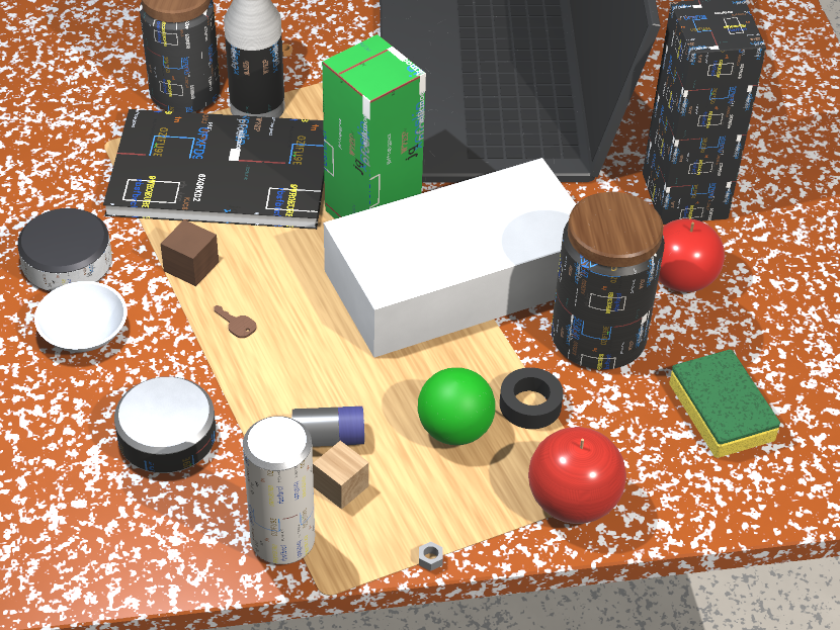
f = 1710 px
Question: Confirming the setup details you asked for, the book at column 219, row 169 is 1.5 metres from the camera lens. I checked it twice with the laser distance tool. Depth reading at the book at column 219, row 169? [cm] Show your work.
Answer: Depth ~ 150.0 cm (given)
No estimate is needed, so the answer is 150.0 cm.
